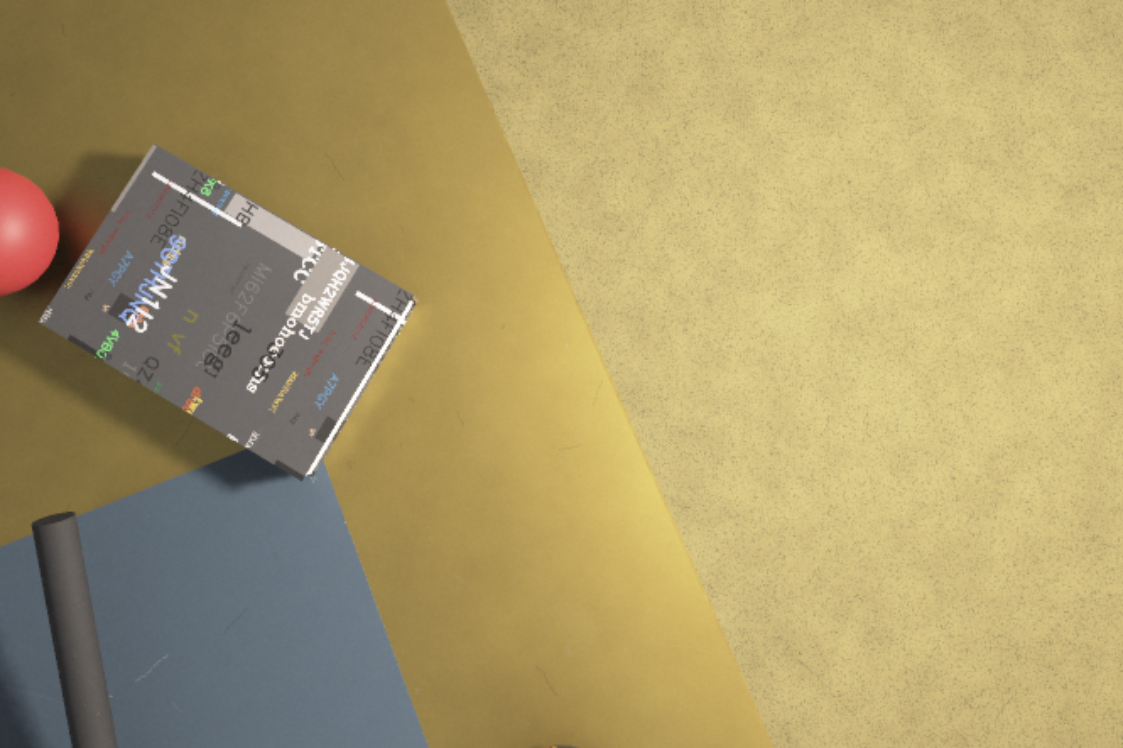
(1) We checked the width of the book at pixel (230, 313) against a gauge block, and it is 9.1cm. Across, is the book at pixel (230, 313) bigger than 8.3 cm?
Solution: yes
